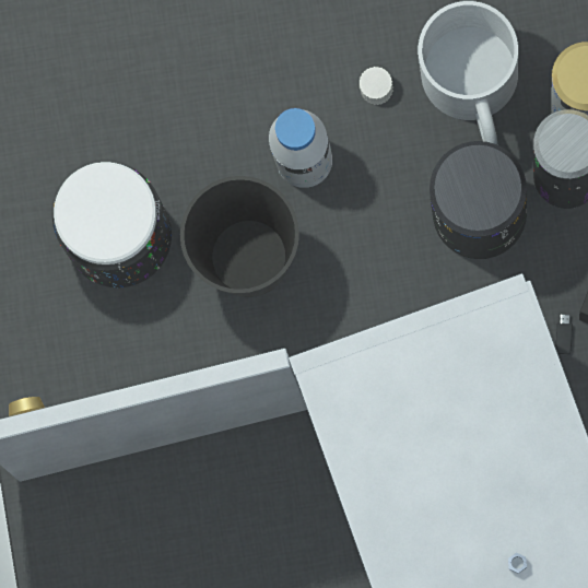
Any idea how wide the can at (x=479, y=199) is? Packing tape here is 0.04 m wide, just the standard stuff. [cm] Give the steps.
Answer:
Distance ≈ 297.9 cm
Endpoints: (431, 200), (526, 200)
Span in pixels = 526 - 431 = 95 px
Focal length ≈ 3920 px
Physical span = distance * span in pixels / focal length = 297.9 * 95 / 3920 = 7.2 cm
